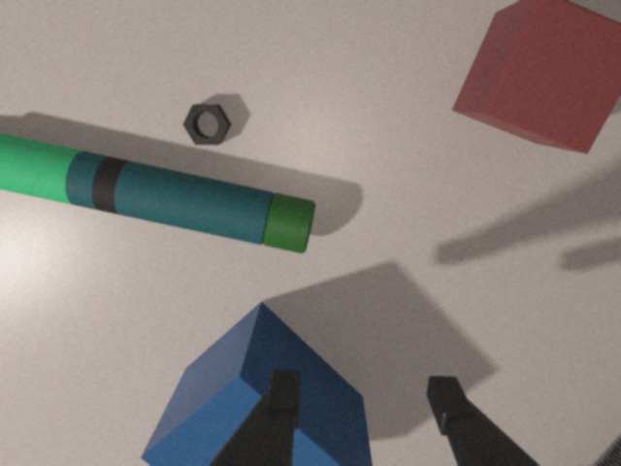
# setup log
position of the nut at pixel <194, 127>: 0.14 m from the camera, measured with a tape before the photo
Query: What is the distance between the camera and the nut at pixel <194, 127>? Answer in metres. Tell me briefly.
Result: The stated value is 0.14 m.
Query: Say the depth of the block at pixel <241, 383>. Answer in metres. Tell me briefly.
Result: It's 0.12 m away.
